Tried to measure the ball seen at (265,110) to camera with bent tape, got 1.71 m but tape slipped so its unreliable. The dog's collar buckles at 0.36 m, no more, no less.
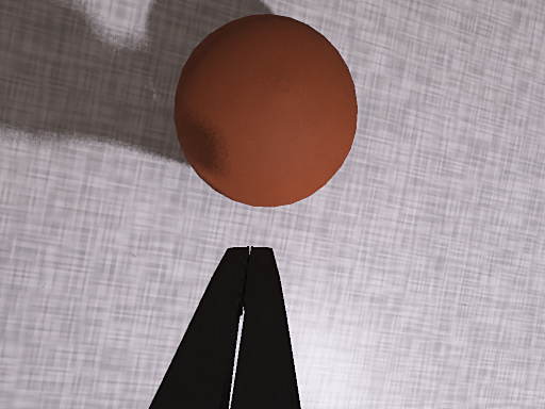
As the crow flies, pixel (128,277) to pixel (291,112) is 0.11 m.
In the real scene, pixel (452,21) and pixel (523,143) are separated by 0.08 m, point to point.
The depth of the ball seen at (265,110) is 0.07 m.
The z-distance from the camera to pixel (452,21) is 0.15 m.
